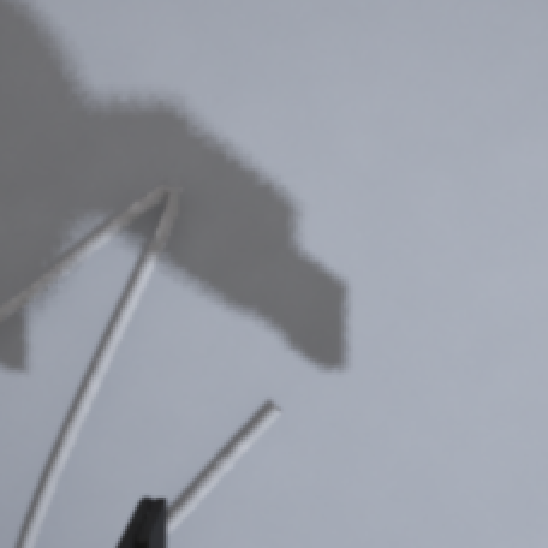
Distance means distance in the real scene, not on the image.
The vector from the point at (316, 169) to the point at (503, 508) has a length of 11.3 centimetres.
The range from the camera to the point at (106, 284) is 23.8 centimetres.
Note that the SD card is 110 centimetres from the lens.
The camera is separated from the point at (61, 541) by 24.8 centimetres.
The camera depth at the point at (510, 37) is 22.7 centimetres.
